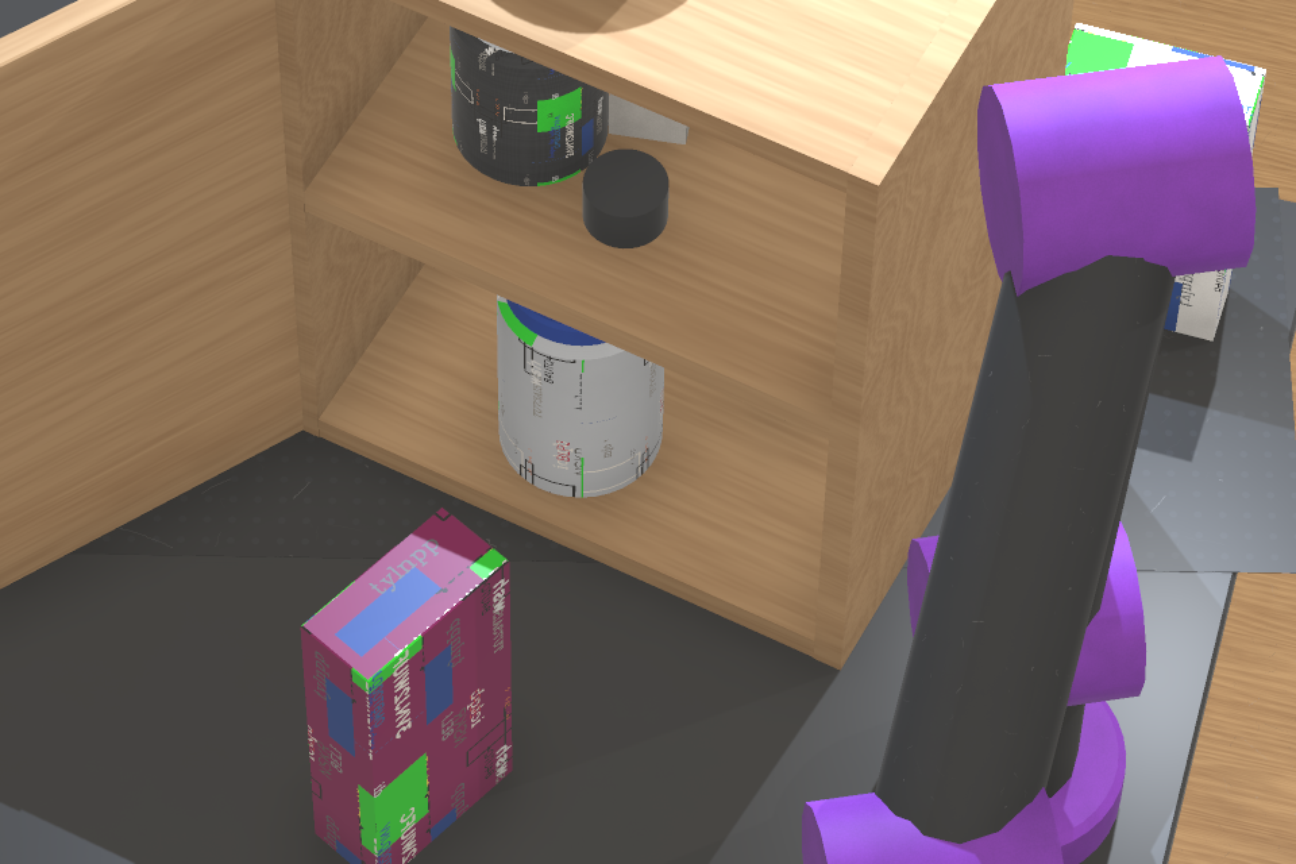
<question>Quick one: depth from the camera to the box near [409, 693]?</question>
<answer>2.51 meters.</answer>
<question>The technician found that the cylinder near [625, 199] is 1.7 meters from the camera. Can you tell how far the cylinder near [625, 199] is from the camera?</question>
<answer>1.7 meters.</answer>
